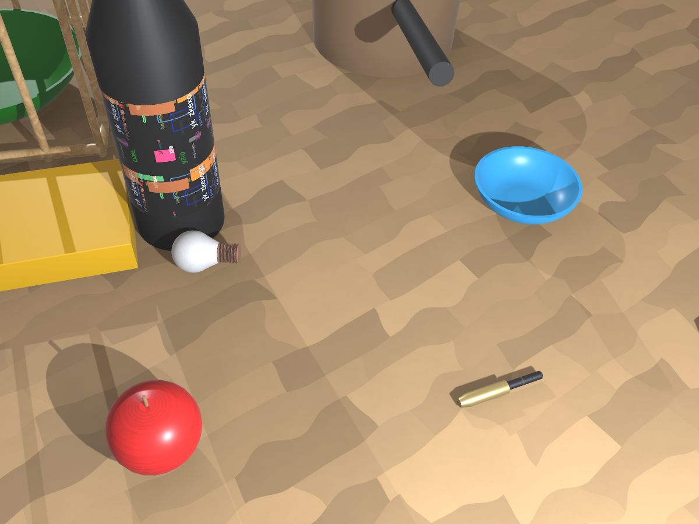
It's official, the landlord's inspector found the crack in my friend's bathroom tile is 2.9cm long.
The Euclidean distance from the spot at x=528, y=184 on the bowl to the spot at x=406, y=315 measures 19.7cm.
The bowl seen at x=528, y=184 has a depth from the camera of 66.7cm.
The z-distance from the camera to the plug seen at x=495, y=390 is 51cm.
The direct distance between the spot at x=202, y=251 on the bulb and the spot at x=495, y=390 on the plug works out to 25.1cm.
